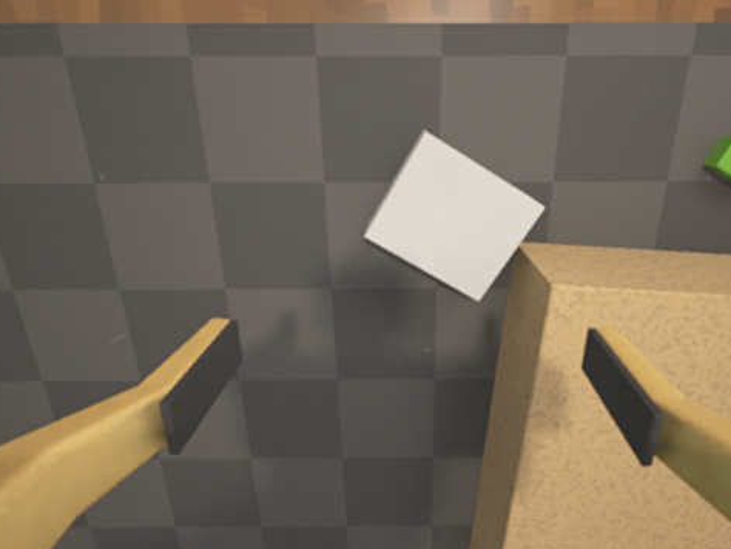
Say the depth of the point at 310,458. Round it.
0.27 metres.
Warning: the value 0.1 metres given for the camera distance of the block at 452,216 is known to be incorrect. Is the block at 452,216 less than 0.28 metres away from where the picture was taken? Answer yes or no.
Yes.
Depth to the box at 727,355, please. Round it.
0.16 metres.
